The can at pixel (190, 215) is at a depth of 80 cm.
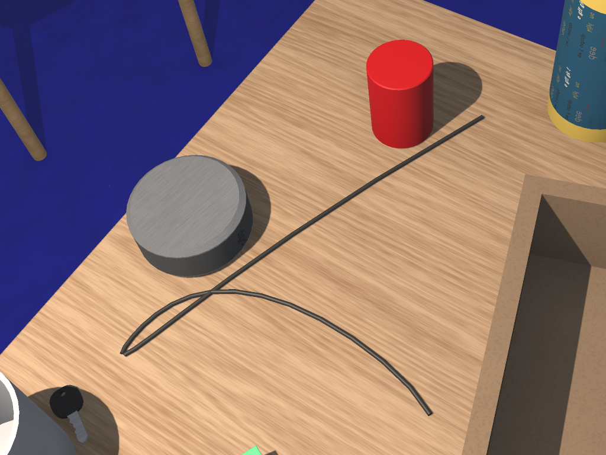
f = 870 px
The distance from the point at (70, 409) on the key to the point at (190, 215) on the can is 20.1 cm.
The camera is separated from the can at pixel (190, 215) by 80 cm.
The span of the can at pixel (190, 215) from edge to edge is 11.2 cm.
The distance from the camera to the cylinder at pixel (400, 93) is 79.6 cm.
